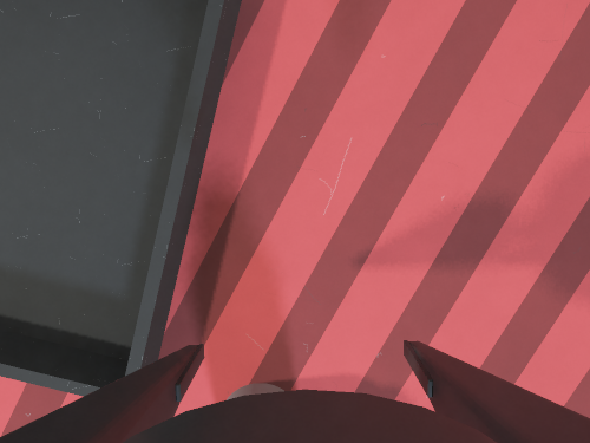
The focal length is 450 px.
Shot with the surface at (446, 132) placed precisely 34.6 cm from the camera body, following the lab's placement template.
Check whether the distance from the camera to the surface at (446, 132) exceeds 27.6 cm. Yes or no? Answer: yes
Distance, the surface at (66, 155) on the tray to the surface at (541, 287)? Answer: ~38.4 cm
